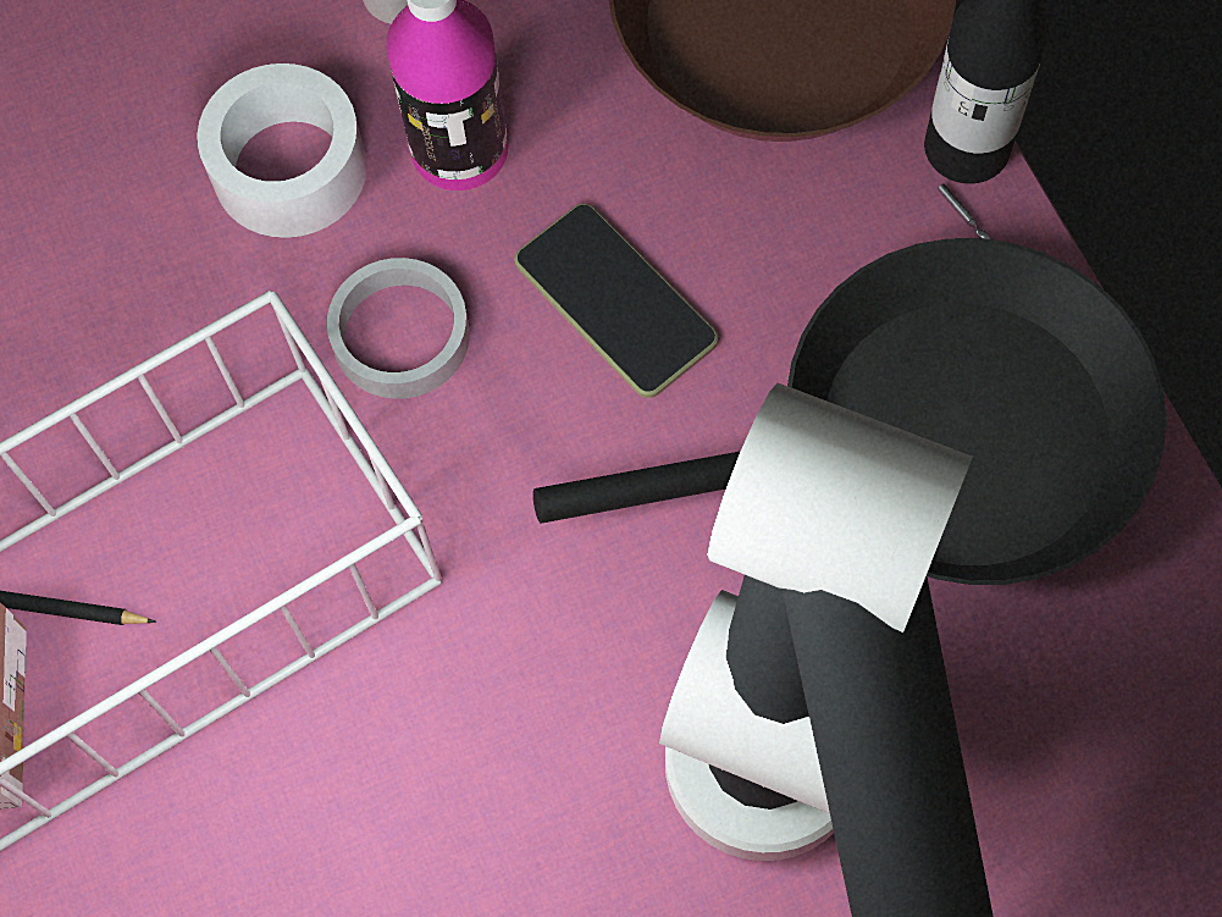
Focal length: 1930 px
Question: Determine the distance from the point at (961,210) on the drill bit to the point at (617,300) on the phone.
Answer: Approximately 0.24 m.

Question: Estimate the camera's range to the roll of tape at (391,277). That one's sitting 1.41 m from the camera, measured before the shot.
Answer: 1.41 m.

